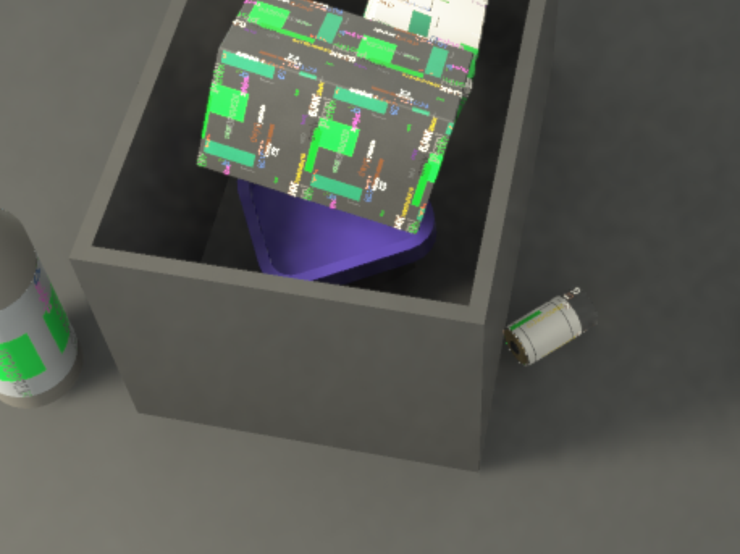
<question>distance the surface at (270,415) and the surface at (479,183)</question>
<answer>About 21.2 cm.</answer>
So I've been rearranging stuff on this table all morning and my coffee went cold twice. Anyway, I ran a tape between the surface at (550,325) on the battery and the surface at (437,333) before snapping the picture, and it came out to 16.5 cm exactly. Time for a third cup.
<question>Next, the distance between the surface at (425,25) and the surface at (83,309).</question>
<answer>About 27.8 cm.</answer>
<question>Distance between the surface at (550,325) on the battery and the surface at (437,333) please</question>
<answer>16.5 cm.</answer>
